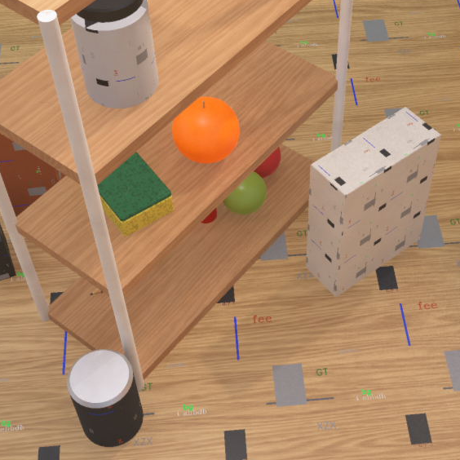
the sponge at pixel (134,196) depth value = 100.1 centimeters.
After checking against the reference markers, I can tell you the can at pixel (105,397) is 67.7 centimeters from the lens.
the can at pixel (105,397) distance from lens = 67.7 centimeters.
